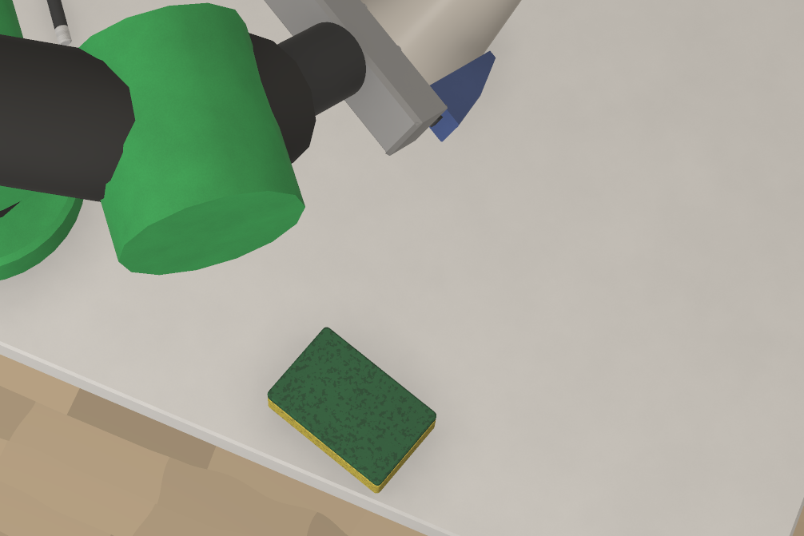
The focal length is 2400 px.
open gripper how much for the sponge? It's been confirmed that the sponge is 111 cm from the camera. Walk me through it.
Depth = 111.0 cm (your figure)
Endpoints: (319, 448), (382, 371)
Size in pixels = √((382 - 319)² + (448 - 371)²) = 99 px
Actual size = depth × size in pixels / focal length = 111.0 × 99 / 2400 = 4.6 cm
